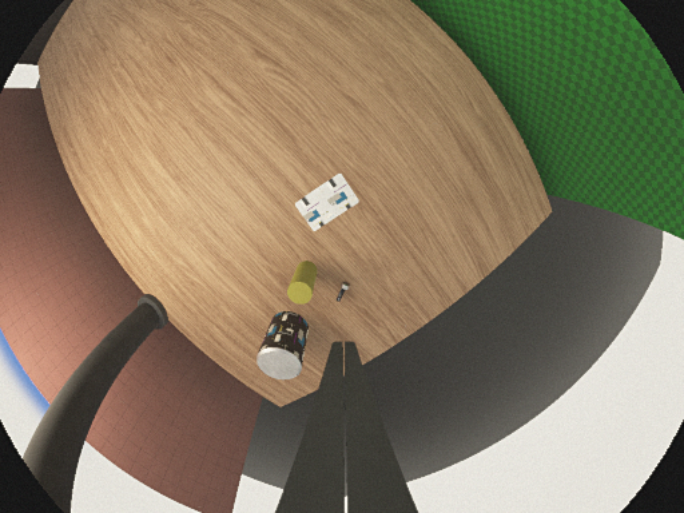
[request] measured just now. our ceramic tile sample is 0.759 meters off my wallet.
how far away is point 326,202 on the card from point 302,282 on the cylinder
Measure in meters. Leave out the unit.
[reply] 0.128
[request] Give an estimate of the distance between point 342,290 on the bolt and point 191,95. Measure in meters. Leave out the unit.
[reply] 0.441
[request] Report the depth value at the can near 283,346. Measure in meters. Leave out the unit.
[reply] 0.329
